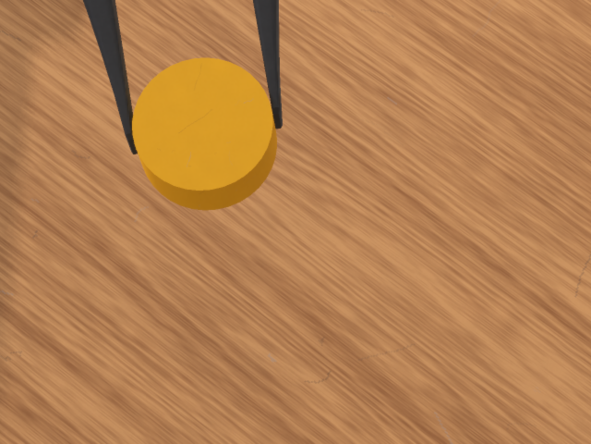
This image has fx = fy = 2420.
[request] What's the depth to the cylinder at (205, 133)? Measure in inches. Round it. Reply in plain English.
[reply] Relative to the camera, the cylinder at (205, 133) sits at a depth of 31 inches.
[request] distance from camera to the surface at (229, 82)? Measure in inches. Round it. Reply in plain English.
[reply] The depth of the surface at (229, 82) is 31 inches.
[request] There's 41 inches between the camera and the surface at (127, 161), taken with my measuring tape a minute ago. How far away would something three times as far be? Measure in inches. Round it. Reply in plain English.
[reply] That comes to 123 inches.
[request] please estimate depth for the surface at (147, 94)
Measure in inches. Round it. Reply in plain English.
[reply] In camera coordinates, the surface at (147, 94) has a depth of 31 inches.
